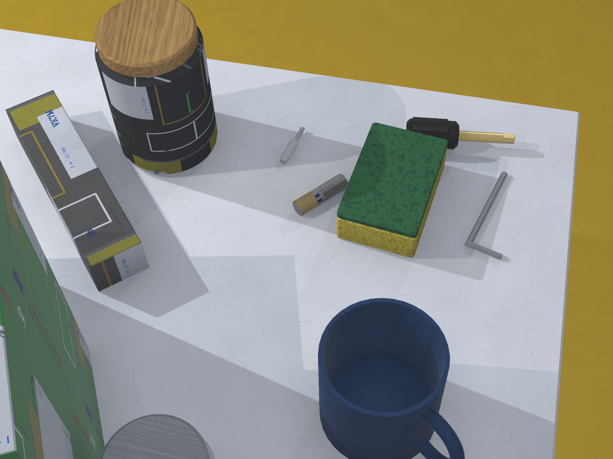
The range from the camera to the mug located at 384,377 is 70.4 centimeters.
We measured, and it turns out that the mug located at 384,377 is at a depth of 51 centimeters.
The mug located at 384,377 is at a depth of 51 centimeters.
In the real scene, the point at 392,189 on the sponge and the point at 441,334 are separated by 12.6 centimeters, point to point.
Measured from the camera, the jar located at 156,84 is 52.5 centimeters away.
